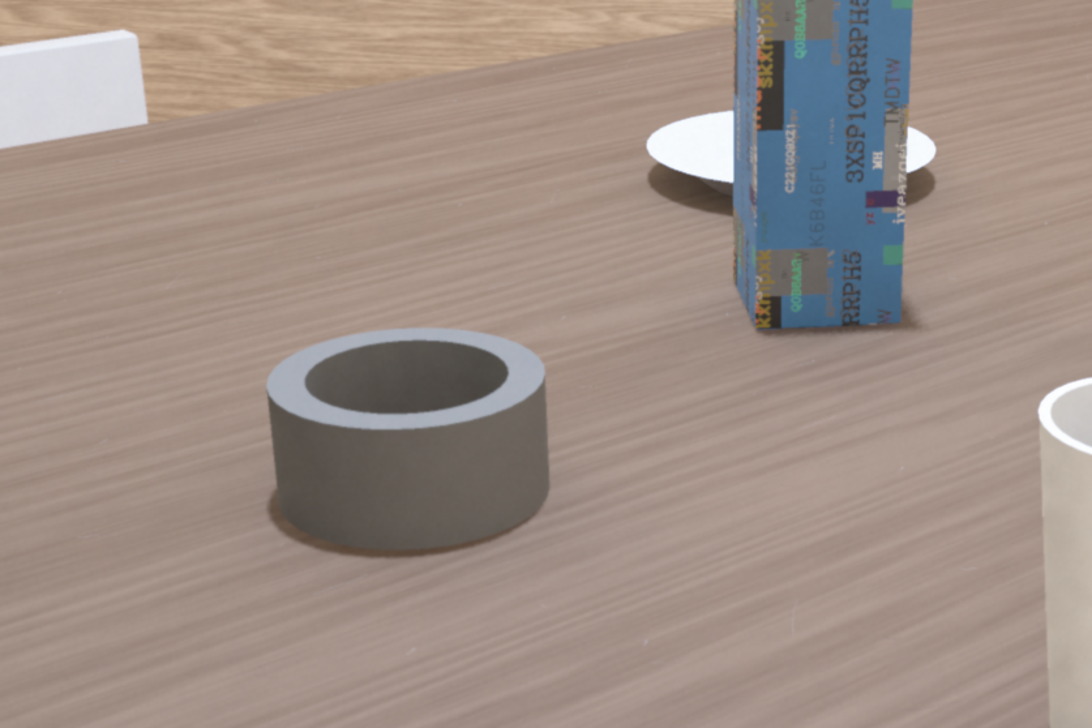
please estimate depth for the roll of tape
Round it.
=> approximately 73 centimeters
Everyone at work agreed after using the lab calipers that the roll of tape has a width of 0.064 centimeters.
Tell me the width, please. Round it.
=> That 0.064 centimeters doesn't fit this picture. I'd estimate 10 centimeters.
